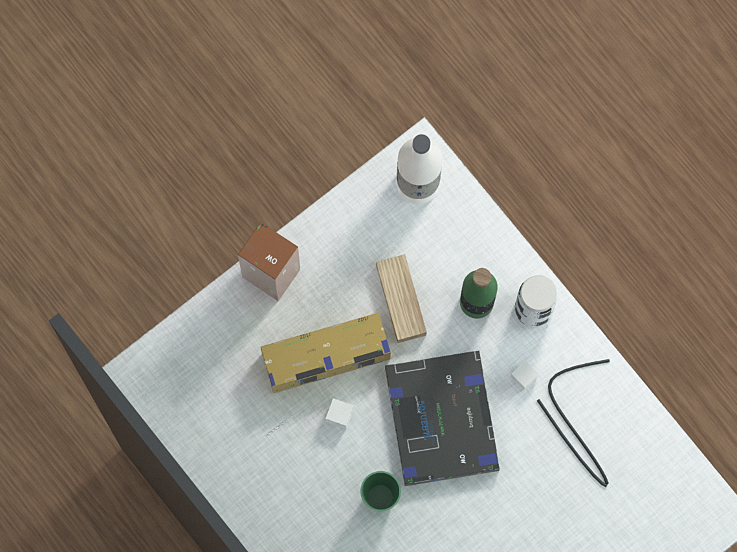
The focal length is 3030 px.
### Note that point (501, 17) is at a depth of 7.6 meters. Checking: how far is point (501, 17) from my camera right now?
7.6 meters

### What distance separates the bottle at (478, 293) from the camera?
6.12 meters

